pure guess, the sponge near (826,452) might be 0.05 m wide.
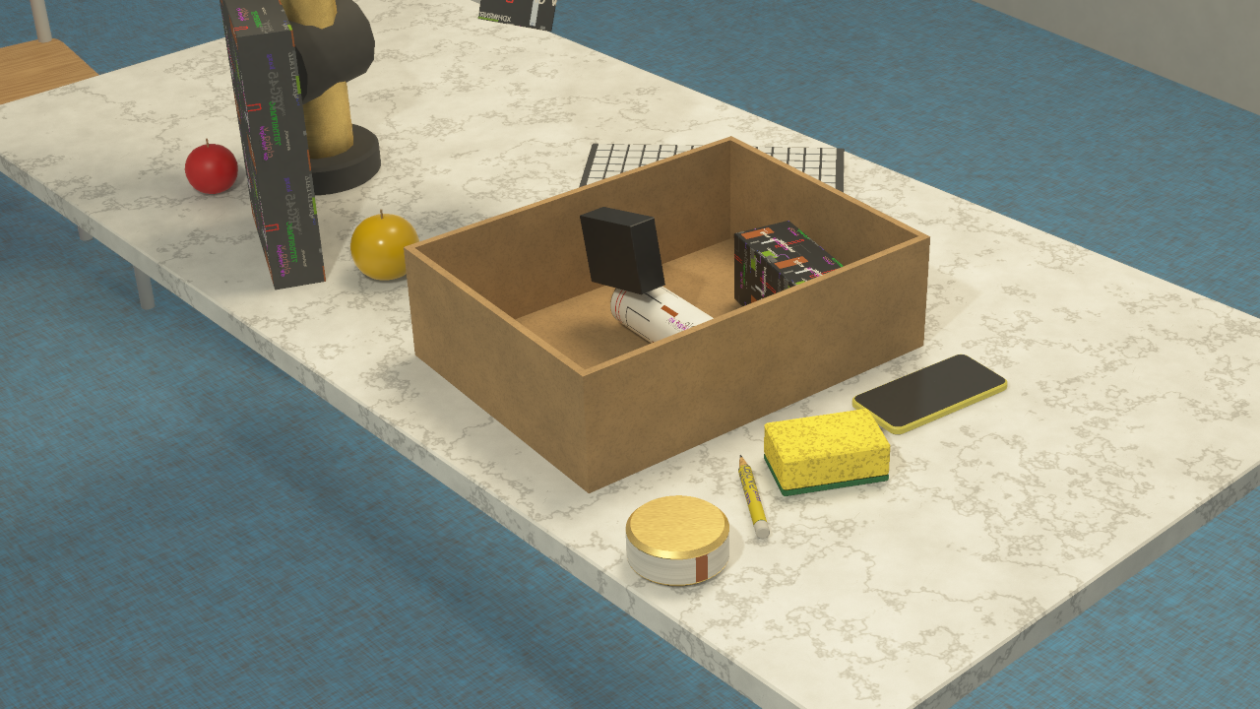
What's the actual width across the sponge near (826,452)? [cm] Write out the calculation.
Depth: about 157.8 cm
Endpoints: (821, 414), (832, 489)
Apparent size = sqrt((832 - 821)^2 + (489 - 414)^2) = 76 px
Focal length: about 1810 px
Actual size = depth * apparent size / focal length = 157.8 * 76 / 1810 = 6.6 cm
